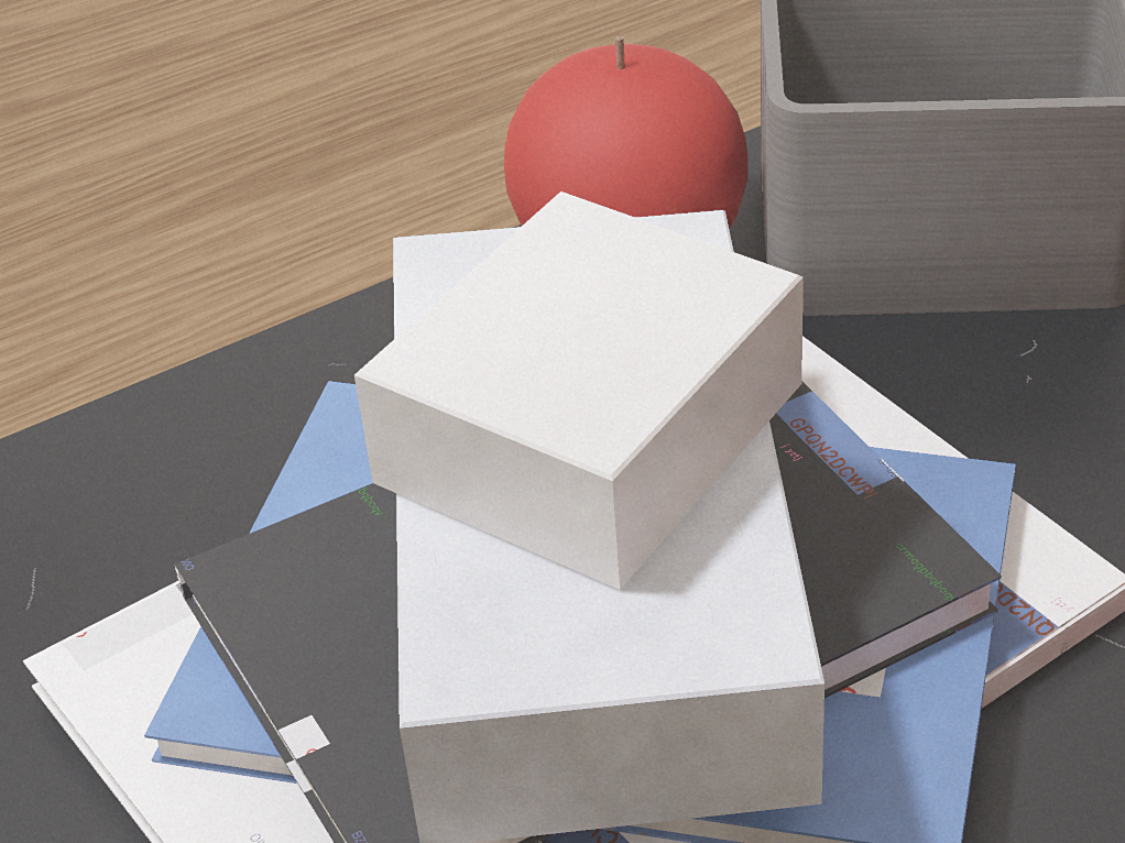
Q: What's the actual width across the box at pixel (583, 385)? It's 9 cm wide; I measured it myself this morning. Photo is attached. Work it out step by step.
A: Real size ~ 9.0 cm (given)
So the width is 9.0 cm.
